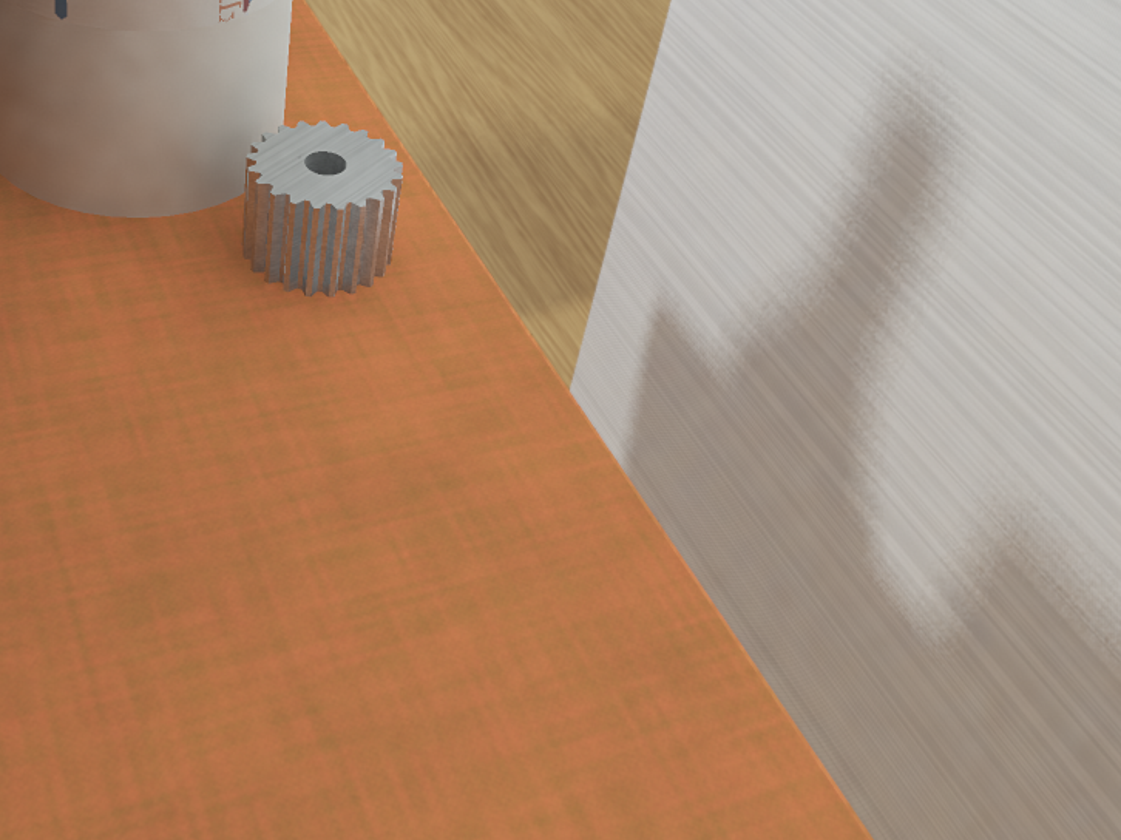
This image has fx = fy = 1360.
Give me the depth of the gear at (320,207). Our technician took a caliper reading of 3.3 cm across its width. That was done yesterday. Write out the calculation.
Actual span = 3.3 cm (as stated)
Edge pixels: (245, 203), (397, 213)
Span in the image = sqrt((397 - 245)^2 + (213 - 203)^2) = 152 px
Distance = focal length * actual span / span in the image = 1360 * 3.3 / 152 = 29.5 cm
